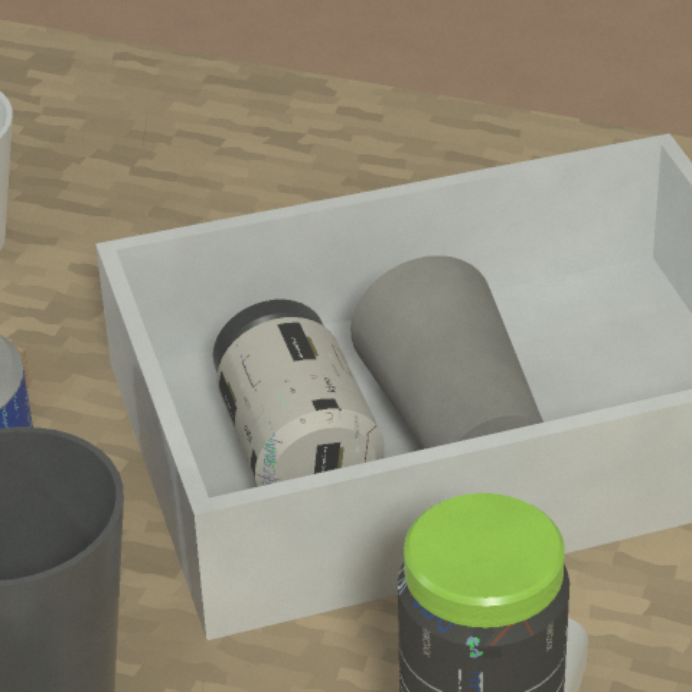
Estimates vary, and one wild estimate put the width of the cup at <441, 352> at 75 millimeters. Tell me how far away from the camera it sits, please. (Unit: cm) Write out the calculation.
Physical size ~ 6.5 cm
Opposite edges: (376, 380), (505, 329)
Size in the image = sqrt((505 - 376)**2 + (380 - 329)**2) = 139 px
Focal length ~ 2170 px
Distance = focal length * physical size / size in the image = 2170 * 6.5 / 139 = 101.5 cm
